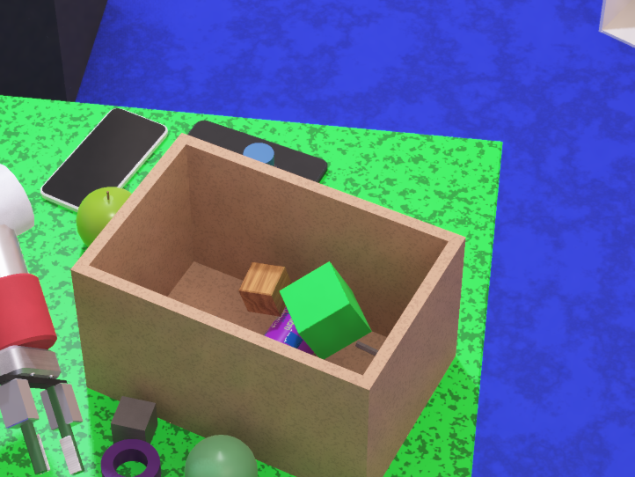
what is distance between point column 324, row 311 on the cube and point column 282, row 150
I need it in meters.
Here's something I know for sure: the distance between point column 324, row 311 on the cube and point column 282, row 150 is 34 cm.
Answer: 0.34 m
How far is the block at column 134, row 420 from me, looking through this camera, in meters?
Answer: 1.75 m
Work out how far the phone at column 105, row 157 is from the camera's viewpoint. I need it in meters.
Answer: 2.02 m
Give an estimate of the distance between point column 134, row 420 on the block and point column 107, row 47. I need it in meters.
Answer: 1.41 m
